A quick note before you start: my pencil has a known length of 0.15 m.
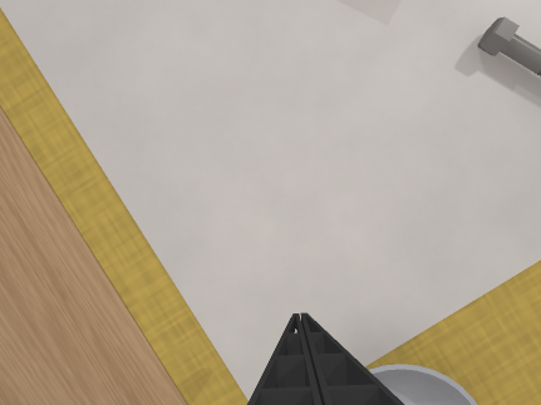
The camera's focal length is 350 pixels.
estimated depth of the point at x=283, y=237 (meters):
0.227
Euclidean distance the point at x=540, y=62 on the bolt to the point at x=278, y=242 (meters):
0.194
